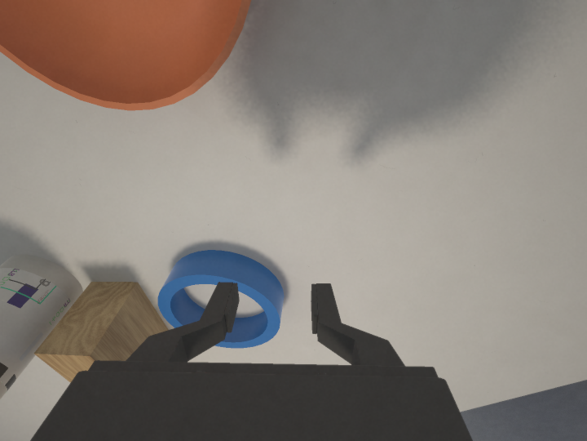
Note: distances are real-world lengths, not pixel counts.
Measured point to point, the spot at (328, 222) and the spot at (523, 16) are 0.13m apart.
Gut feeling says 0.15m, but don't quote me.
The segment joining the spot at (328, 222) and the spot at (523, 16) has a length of 0.13m.
